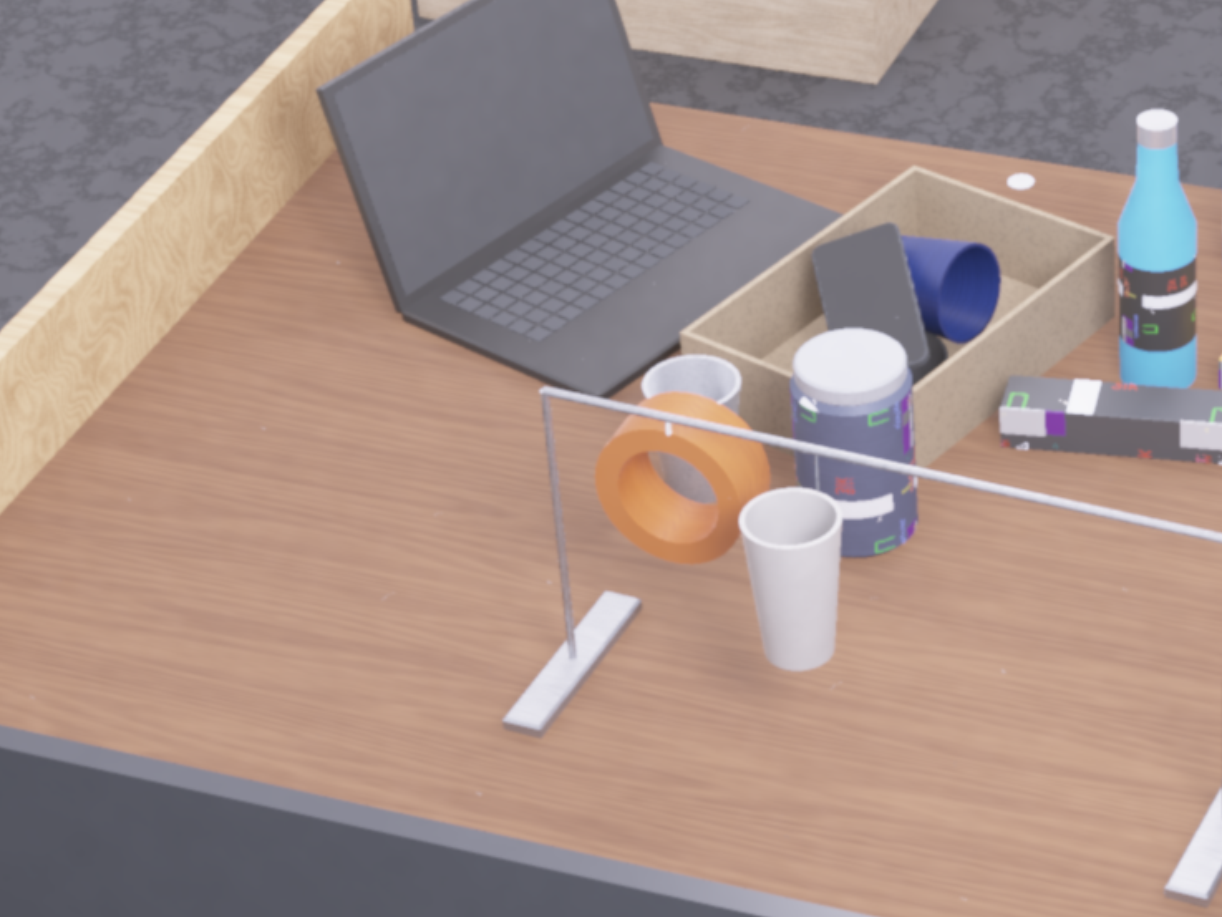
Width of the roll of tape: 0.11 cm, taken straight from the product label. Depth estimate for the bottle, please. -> 3.03 m, roughly.
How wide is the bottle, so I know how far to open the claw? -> Maybe 0.06 m.
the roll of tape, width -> It looks closer to 0.11 m, so I'd double-check that 0.11 cm.
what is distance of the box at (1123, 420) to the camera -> Approximately 3.01 m.
